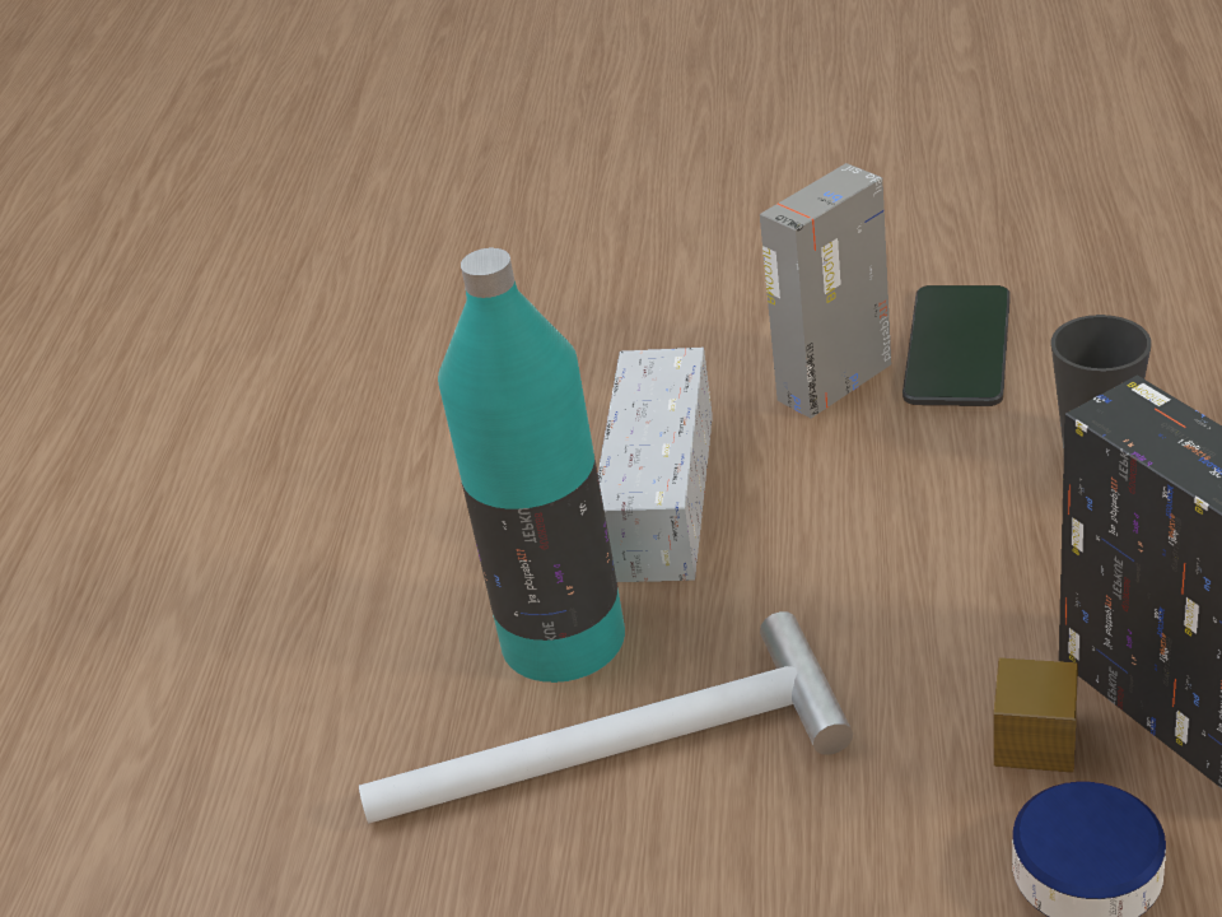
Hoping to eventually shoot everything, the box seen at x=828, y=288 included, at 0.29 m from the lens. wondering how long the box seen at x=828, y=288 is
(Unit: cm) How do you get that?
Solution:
Distance from the camera ≈ 140.2 cm
Edge pixels: (820, 178), (831, 404)
Span in the image = sqrt((831 - 820)^2 + (404 - 178)^2) = 226 px
Focal length ≈ 1820 px
Real span = distance from the camera * span in the image / focal length = 140.2 * 226 / 1820 = 17.4 cm
